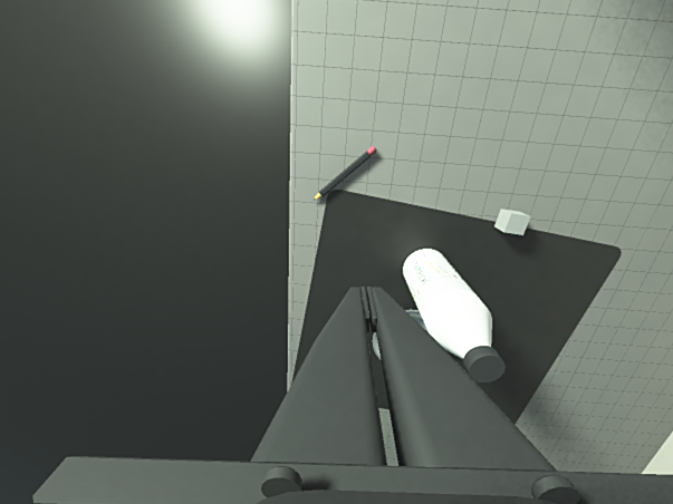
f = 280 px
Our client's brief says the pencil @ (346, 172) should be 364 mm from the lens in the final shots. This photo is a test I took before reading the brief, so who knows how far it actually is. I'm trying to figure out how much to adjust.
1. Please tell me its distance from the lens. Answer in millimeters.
The range from the camera to the pencil @ (346, 172) is 369 millimetres.
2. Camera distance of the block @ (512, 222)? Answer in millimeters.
The z-distance from the camera to the block @ (512, 222) is 371 millimetres.
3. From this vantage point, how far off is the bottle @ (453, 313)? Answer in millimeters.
The distance between the lens and the bottle @ (453, 313) is 281 millimetres.
